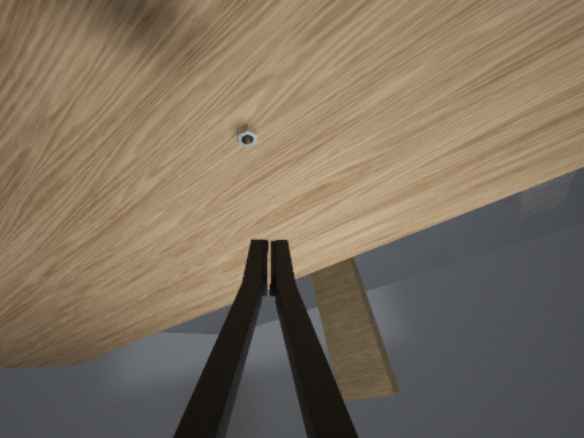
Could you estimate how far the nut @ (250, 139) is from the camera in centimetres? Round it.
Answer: 18
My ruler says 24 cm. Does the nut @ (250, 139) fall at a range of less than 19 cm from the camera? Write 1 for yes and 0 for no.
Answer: 0
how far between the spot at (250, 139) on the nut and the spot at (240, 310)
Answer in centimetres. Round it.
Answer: 17
